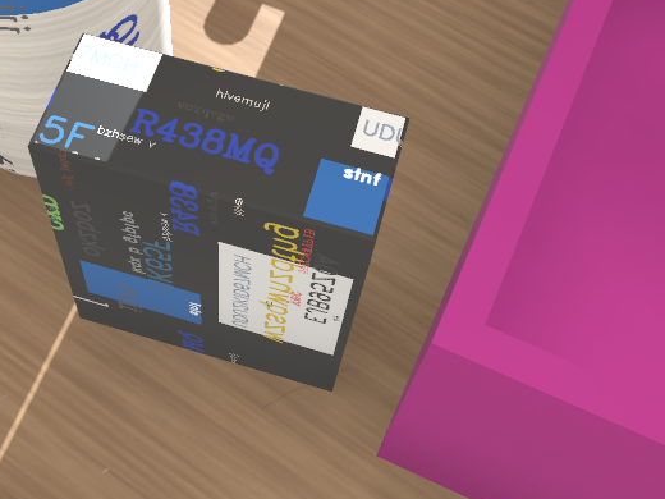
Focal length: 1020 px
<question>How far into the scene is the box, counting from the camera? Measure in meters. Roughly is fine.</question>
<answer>0.19 meters</answer>
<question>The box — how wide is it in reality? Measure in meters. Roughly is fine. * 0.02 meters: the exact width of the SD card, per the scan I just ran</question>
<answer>0.07 meters</answer>
